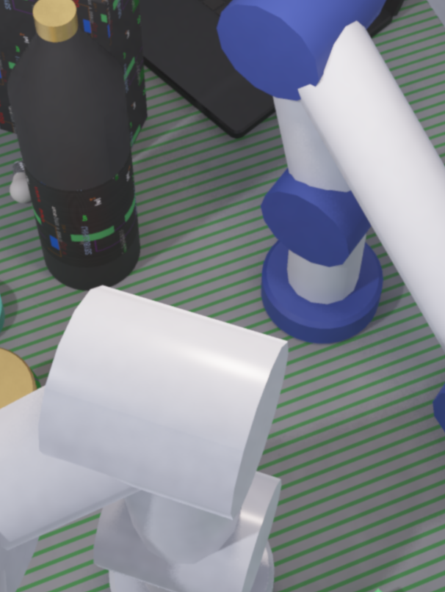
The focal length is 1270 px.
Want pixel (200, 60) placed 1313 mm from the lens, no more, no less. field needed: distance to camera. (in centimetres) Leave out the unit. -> 125.3
